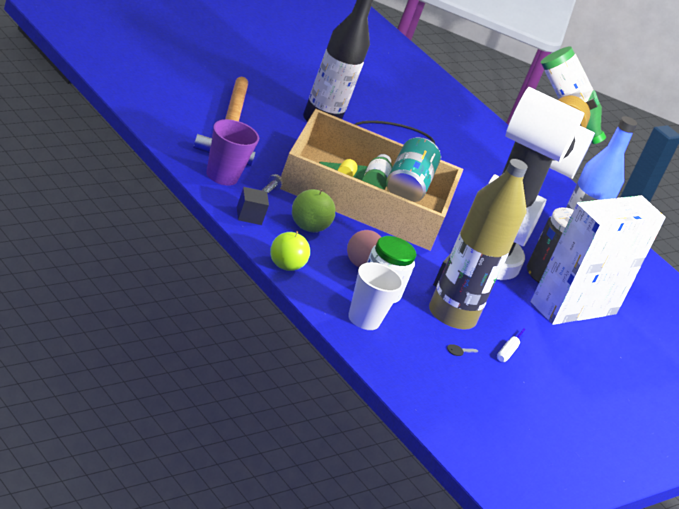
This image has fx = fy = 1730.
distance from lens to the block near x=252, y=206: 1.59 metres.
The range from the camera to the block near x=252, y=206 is 1.59 metres.
